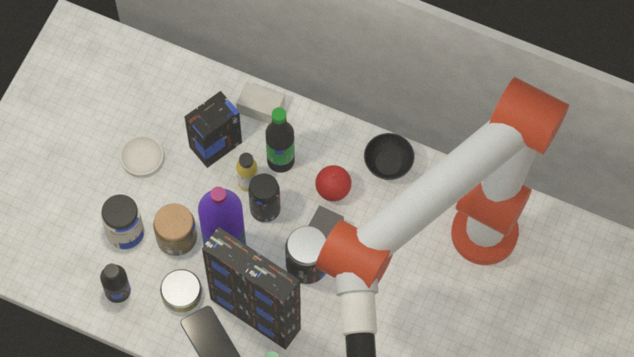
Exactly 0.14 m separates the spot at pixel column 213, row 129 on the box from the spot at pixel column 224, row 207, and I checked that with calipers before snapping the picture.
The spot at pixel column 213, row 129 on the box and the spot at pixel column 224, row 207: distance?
0.14 m
